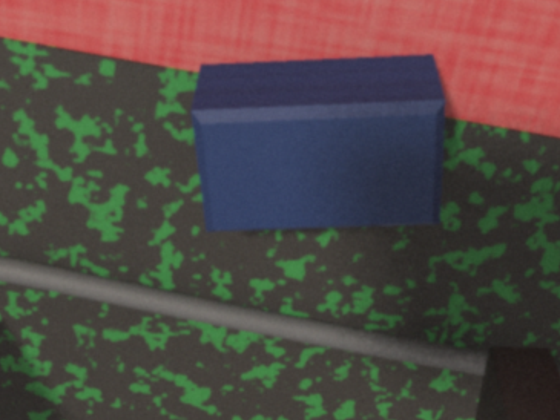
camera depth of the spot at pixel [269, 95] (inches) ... 5
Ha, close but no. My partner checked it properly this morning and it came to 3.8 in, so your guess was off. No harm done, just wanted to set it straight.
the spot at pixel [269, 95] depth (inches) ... 3.8
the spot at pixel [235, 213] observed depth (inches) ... 4
